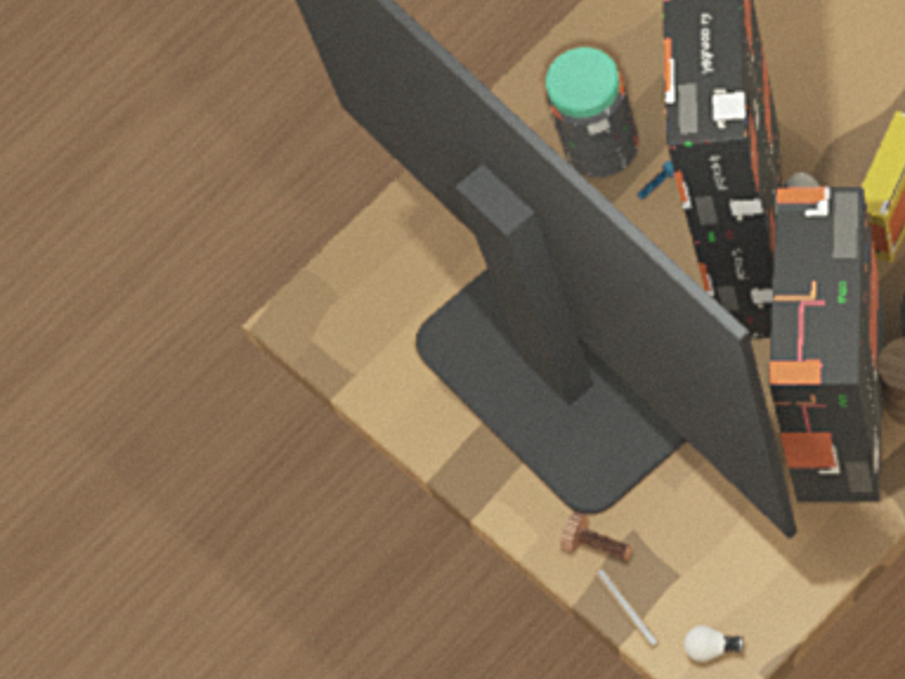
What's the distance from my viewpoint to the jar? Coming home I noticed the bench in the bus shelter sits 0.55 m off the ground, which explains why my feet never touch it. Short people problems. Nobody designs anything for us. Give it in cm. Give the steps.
True size ~ 5.6 cm
Opposite edges: (556, 122), (626, 102)
Apparent size = sqrt((626 - 556)**2 + (122 - 102)**2) = 73 px
Focal length ~ 3170 px
Depth = focal length * true size / apparent size = 3170 * 5.6 / 73 = 243.2 cm
